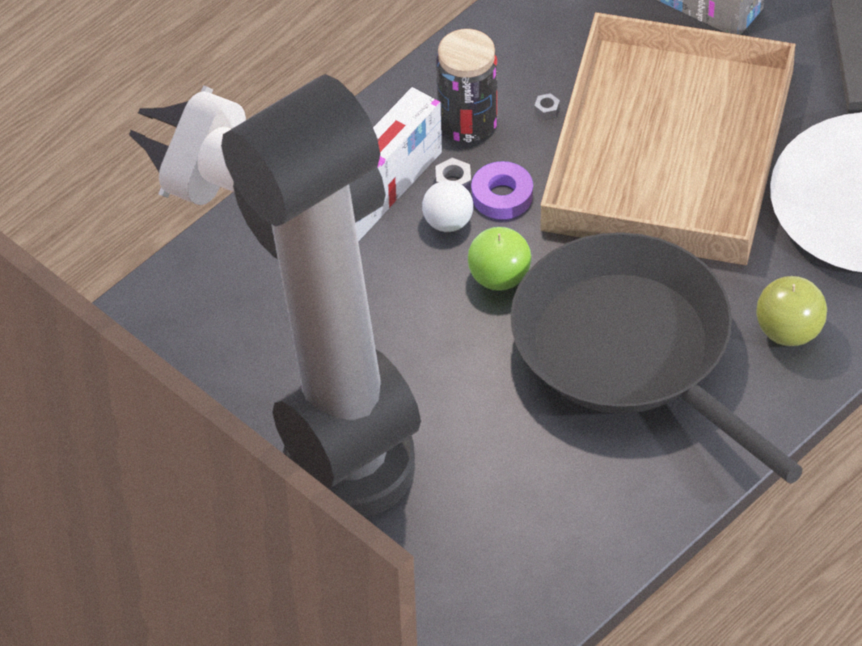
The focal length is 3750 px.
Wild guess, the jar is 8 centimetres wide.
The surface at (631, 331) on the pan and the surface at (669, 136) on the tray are 29 centimetres apart.
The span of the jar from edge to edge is 7 centimetres.
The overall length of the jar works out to 13 centimetres.
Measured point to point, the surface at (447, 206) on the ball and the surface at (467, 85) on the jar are 14 centimetres apart.
